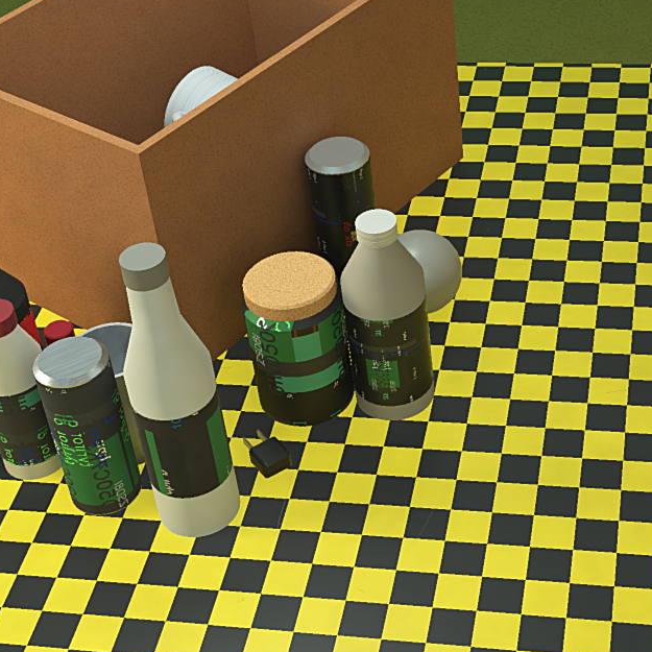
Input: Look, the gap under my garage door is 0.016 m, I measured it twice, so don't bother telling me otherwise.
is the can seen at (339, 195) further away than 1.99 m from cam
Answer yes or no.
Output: No.
